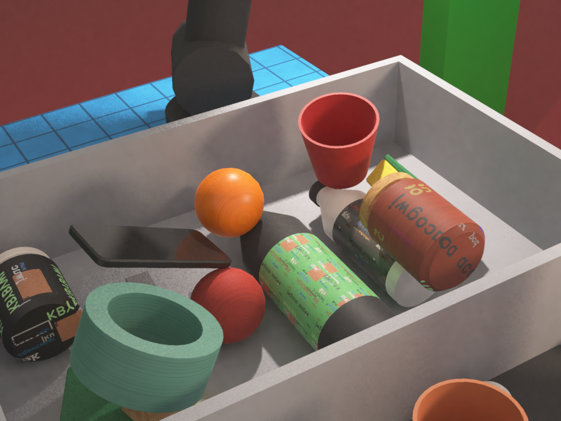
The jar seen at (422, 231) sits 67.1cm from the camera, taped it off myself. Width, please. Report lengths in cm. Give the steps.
Depth = 67.1 cm (from the question)
Opposite edges: (396, 260), (446, 200)
Apparent span = sqrt((446 - 396)**2 + (260 - 200)**2) = 78 px
Focal length ~ 820 px
Actual span = depth * apparent span / focal length = 67.1 * 78 / 820 = 6.4 cm
